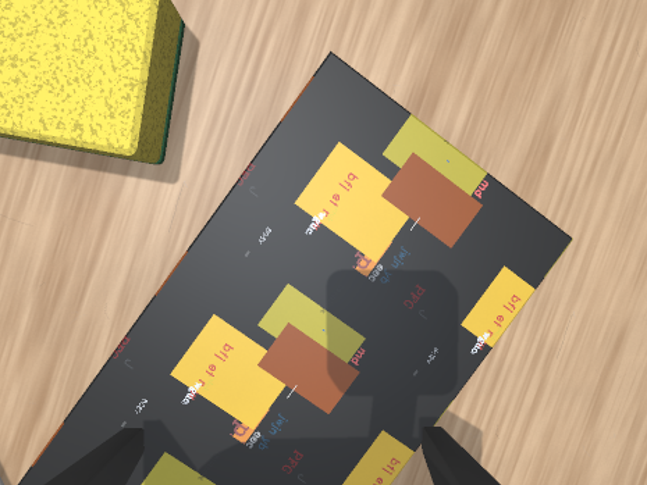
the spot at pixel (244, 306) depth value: 156 millimeters.
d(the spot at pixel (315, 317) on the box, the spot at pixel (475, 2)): 154 millimeters.
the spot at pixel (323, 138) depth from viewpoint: 153 millimeters.
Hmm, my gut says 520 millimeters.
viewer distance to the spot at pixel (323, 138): 153 millimeters.
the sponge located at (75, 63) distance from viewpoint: 160 millimeters.
